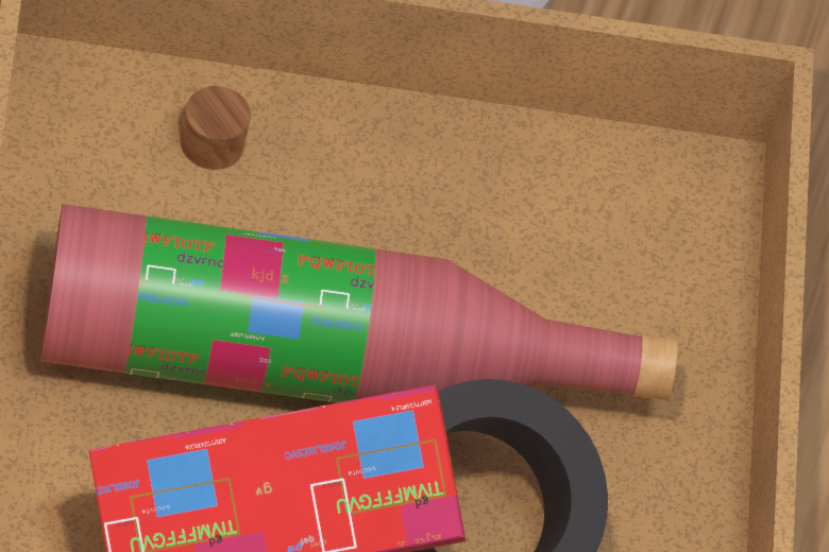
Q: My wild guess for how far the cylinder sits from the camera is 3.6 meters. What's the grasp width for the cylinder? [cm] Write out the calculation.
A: Distance ≈ 274.8 cm
Endpoints: (184, 121), (246, 134)
Size in pixels = sqrt((246 - 184)^2 + (134 - 121)^2) = 63 px
Focal length ≈ 5600 px
Real size = distance * size in pixels / focal length = 274.8 * 63 / 5600 = 3.1 cm
